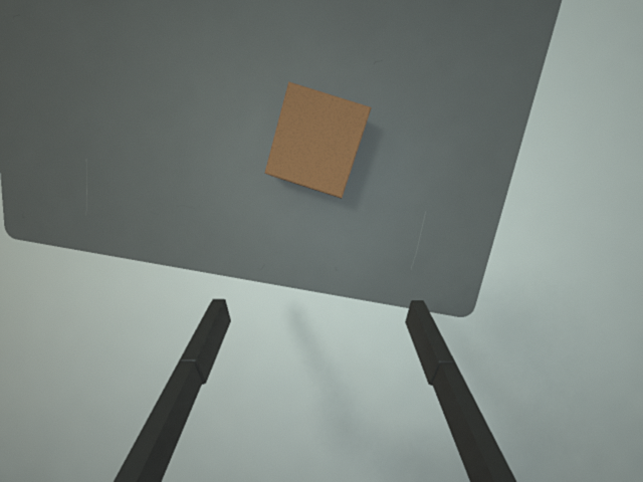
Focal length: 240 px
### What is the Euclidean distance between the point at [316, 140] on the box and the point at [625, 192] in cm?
~23.1 cm

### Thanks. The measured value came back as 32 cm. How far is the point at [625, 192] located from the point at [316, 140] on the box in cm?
32 cm

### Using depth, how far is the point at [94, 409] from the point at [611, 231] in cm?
~68.3 cm

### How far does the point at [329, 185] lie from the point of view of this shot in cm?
~22.8 cm

